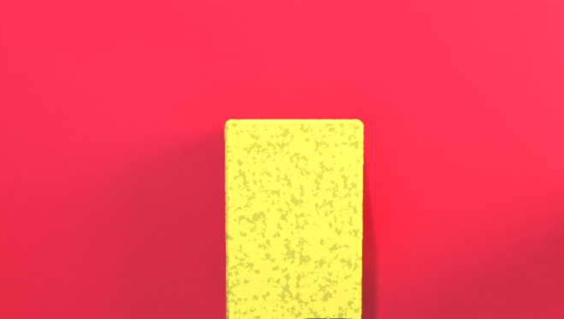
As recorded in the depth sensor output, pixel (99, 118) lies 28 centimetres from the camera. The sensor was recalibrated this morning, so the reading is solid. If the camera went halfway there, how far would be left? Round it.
Going by the figure you gave, it's 14 centimetres.
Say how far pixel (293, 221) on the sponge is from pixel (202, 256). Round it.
Straight line: 7 centimetres.
